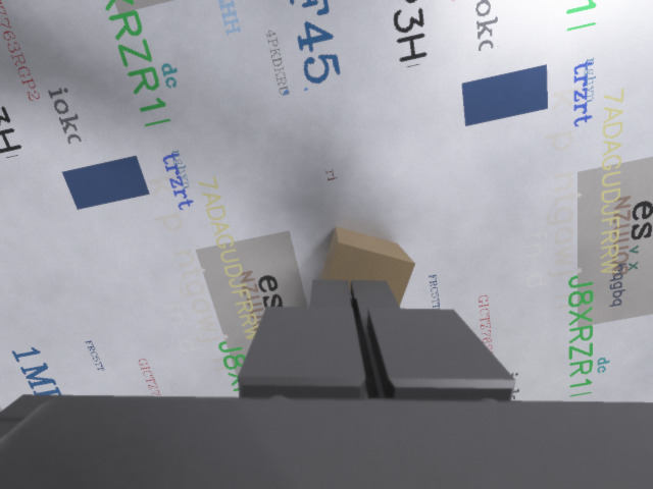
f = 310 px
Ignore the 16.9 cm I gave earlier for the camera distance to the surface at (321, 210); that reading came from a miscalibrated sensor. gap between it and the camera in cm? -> 15.9 cm
